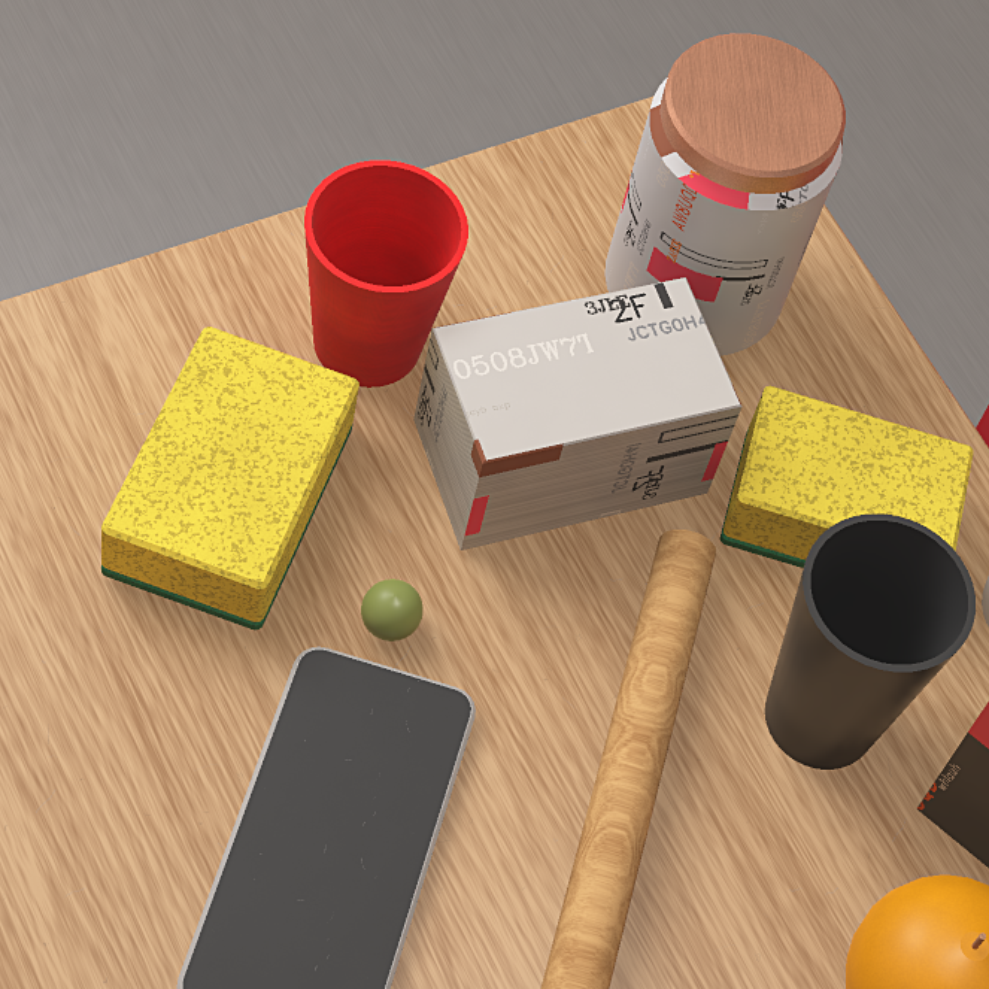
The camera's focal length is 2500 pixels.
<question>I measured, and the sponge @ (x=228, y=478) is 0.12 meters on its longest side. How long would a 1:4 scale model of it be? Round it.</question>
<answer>That would be 0.03 meters.</answer>
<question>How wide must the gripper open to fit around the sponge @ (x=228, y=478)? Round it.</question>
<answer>0.08 meters wide.</answer>
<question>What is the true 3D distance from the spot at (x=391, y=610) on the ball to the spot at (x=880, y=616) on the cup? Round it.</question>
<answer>I get 0.21 meters.</answer>
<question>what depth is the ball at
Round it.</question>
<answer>Depth: 1.07 meters.</answer>
